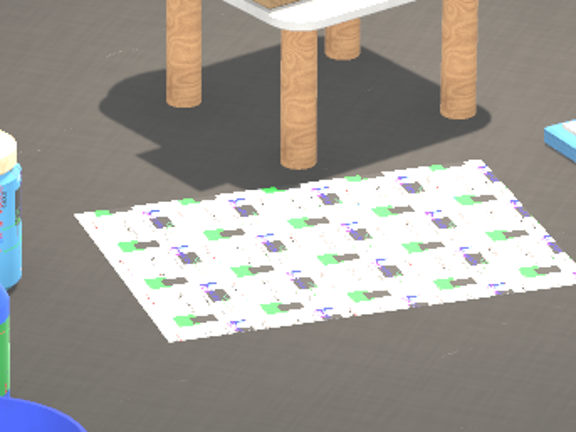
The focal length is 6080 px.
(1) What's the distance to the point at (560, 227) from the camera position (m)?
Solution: 4.15
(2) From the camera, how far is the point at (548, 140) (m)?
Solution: 4.27
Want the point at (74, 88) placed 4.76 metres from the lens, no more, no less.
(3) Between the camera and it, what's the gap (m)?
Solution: 4.36
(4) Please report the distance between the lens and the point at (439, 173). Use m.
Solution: 4.23
